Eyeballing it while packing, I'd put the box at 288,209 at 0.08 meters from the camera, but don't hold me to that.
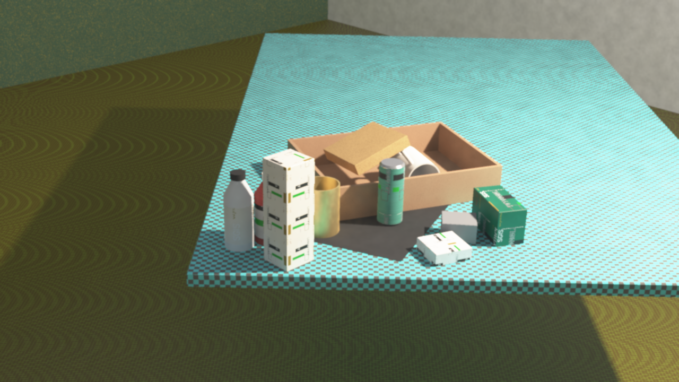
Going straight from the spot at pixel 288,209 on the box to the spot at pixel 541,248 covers 0.53 meters.
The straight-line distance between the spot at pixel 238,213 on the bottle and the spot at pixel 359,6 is 4.5 meters.
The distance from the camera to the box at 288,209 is 1.7 meters.
